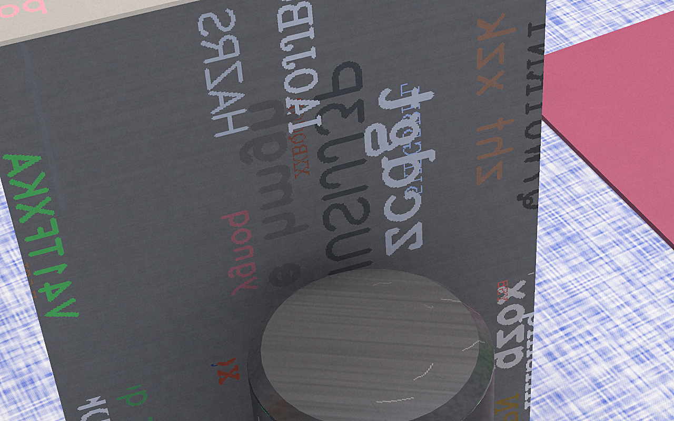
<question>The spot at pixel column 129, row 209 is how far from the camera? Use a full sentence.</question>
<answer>The depth of the spot at pixel column 129, row 209 is 39.5 cm.</answer>
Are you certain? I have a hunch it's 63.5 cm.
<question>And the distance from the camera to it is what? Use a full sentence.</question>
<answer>The z-distance from the camera to the spot at pixel column 129, row 209 is 39.5 cm.</answer>
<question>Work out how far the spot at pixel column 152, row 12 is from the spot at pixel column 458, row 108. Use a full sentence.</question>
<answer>The distance from the spot at pixel column 152, row 12 to the spot at pixel column 458, row 108 is 9.5 cm.</answer>
